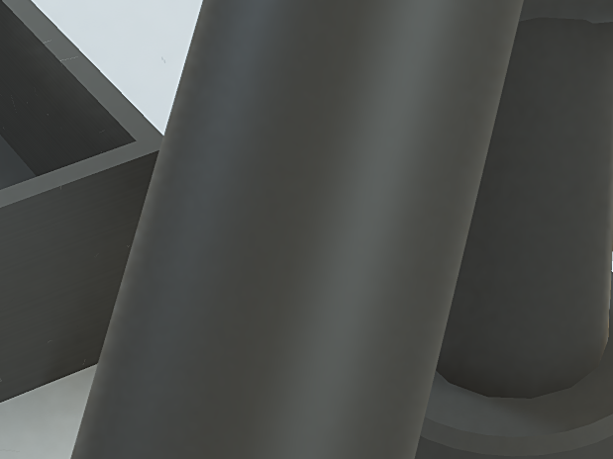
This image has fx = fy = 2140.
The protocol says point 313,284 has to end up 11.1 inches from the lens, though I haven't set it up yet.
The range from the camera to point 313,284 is 14 inches.
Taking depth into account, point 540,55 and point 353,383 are 9.1 inches apart.
